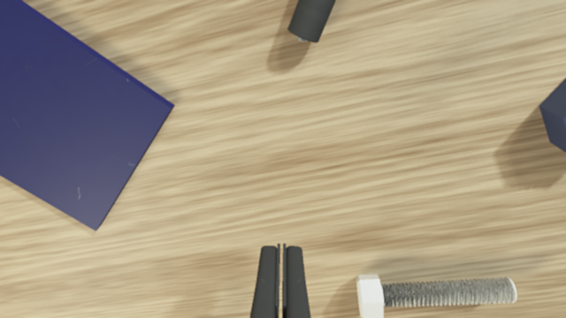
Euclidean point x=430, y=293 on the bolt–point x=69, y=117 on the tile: 15.5 cm
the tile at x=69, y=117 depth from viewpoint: 13.3 cm
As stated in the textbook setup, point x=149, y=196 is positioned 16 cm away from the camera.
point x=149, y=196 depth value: 16 cm
